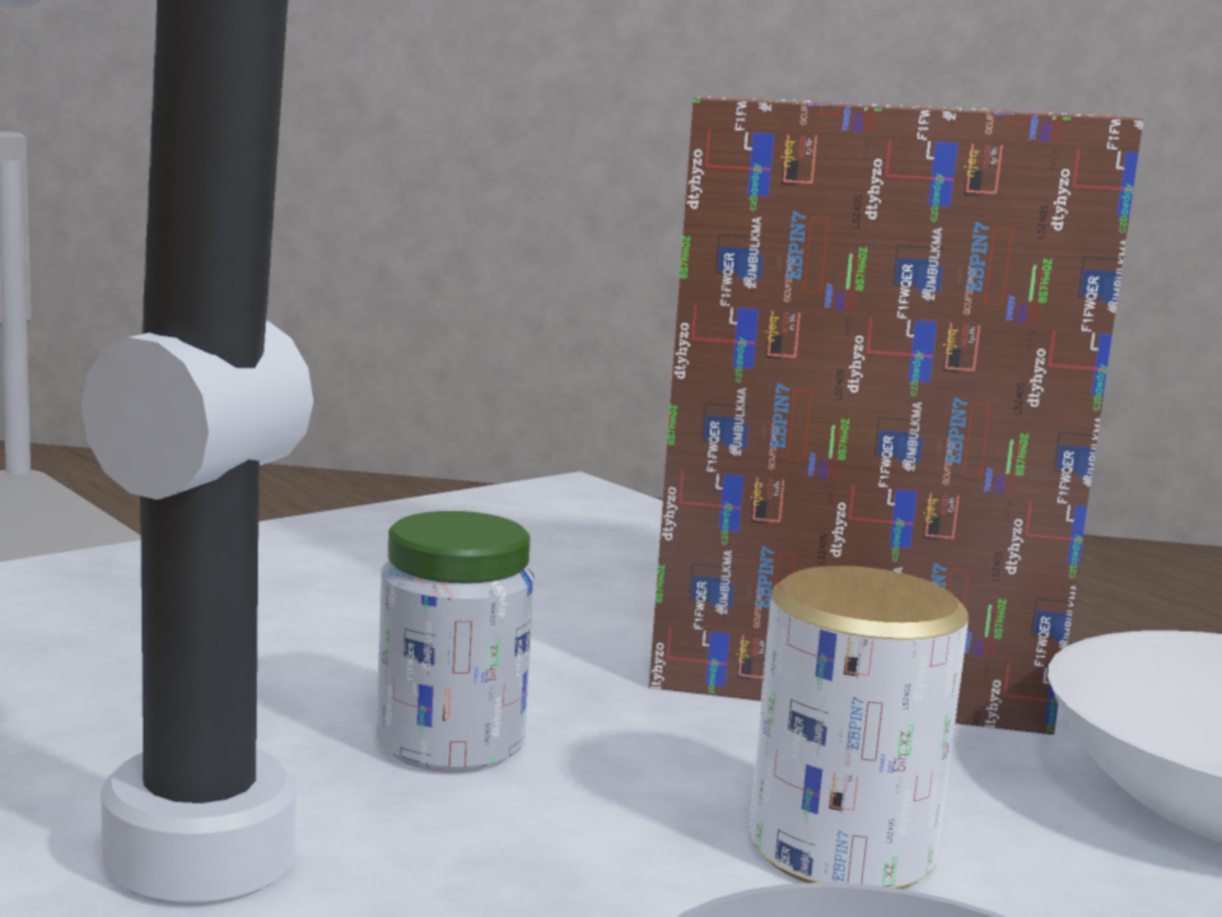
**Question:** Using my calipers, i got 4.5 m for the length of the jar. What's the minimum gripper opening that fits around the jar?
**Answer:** ~2.6 in

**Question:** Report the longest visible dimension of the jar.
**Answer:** About 4.5 in, going by the photo. Is 4.5 m a typo?

